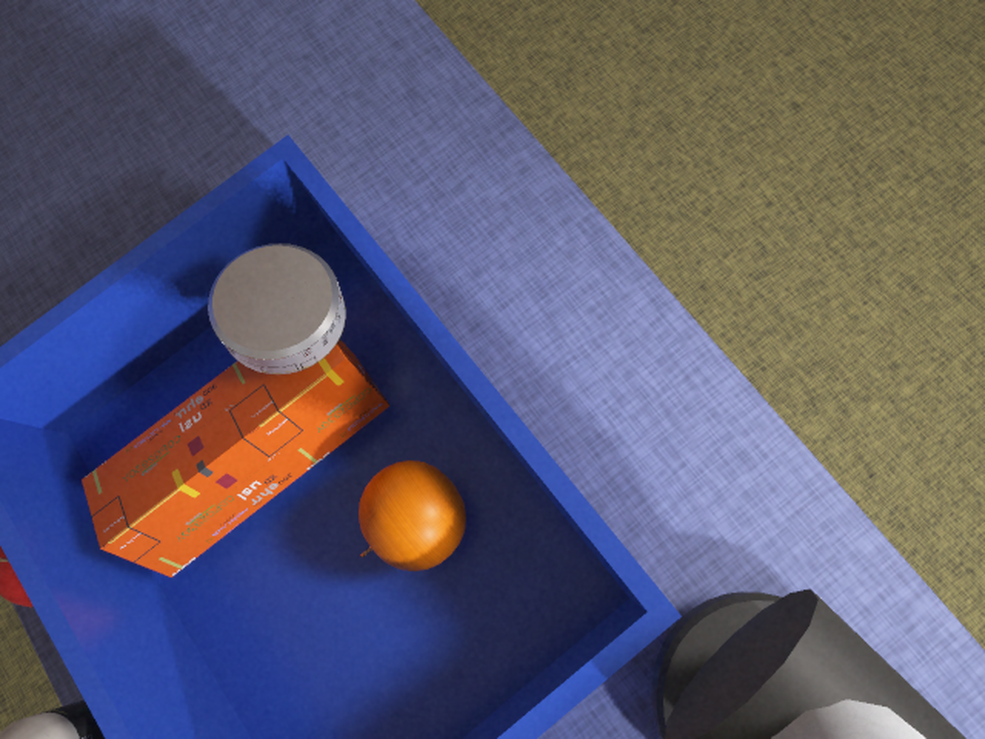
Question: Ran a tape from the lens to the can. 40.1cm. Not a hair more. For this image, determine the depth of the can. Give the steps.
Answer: Distance from the camera ≈ 40.1 cm (as stated)
There's nothing to calculate: the depth is 40.1 cm.
